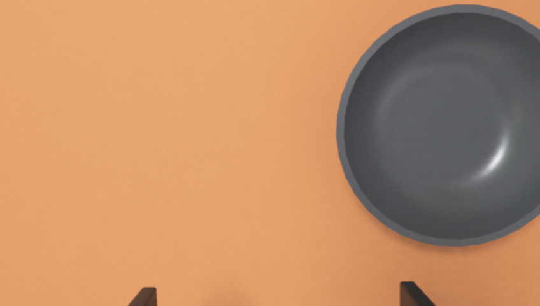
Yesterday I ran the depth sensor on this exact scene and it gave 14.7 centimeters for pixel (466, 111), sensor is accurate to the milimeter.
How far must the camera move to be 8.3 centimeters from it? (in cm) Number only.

6.4

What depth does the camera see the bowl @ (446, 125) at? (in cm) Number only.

14.8

